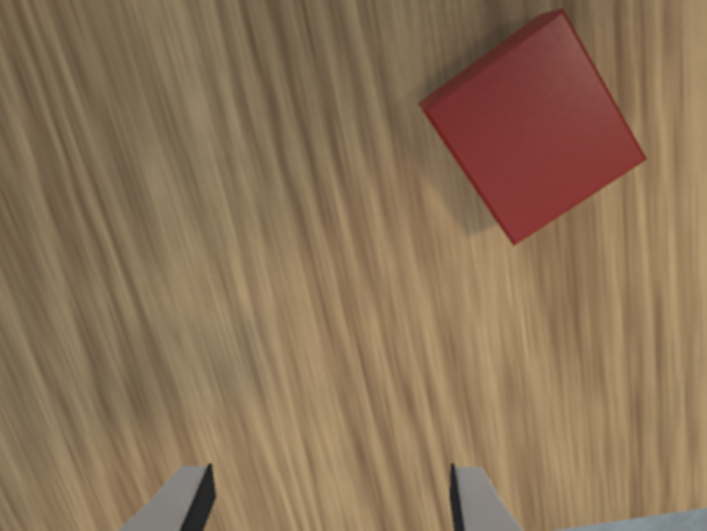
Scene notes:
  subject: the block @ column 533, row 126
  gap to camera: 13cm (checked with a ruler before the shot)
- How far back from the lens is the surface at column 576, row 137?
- 13cm
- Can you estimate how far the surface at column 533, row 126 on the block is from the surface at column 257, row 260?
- 8.2cm
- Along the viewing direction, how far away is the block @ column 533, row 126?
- 13cm
